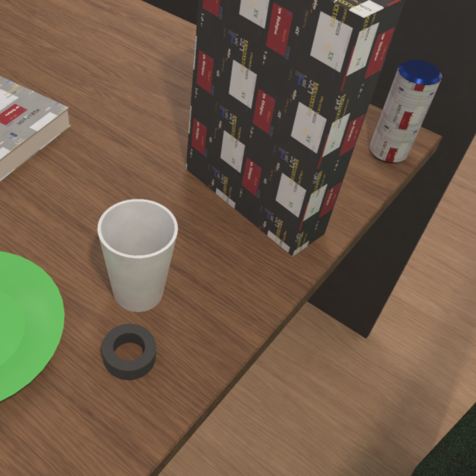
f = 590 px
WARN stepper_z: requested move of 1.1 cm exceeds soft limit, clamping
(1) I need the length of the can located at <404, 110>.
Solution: I'd say 13.8 cm.
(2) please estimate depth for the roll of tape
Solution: Maybe 57.7 cm.
